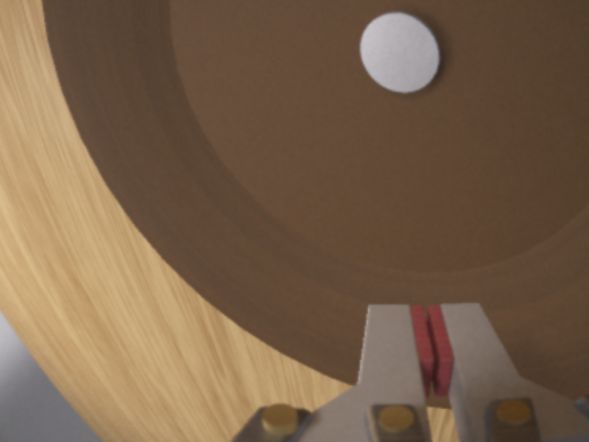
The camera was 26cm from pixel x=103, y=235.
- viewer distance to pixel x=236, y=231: 17.2cm
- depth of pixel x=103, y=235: 26cm
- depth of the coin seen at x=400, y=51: 10.4cm
